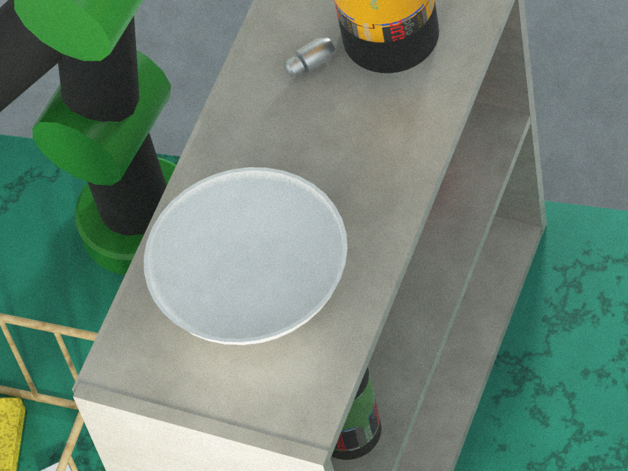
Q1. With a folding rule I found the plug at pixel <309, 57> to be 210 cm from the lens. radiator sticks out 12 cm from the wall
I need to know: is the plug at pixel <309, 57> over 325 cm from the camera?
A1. No

